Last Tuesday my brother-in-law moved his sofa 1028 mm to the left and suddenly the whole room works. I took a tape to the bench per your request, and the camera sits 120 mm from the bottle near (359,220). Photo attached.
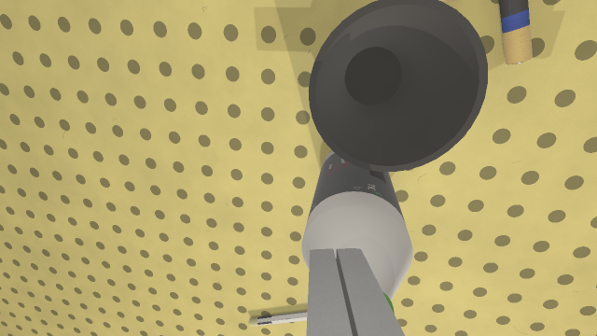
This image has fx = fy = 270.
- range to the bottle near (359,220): 120 mm
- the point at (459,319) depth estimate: 269 mm
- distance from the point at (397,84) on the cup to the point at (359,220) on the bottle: 121 mm
